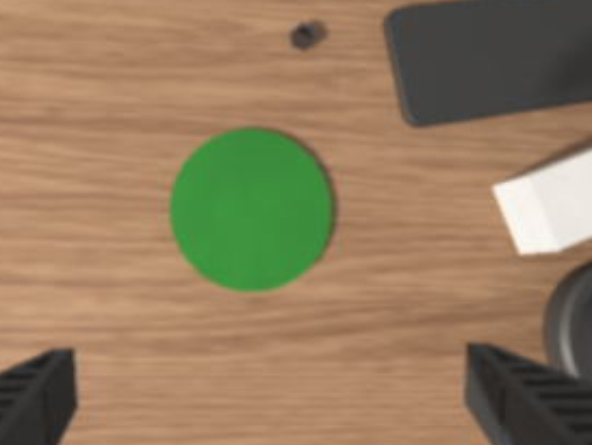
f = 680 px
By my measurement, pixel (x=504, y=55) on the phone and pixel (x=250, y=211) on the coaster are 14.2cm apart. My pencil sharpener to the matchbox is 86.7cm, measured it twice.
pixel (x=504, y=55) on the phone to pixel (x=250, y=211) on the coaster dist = 14.2cm
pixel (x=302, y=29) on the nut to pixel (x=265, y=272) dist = 11cm
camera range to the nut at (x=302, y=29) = 30.6cm
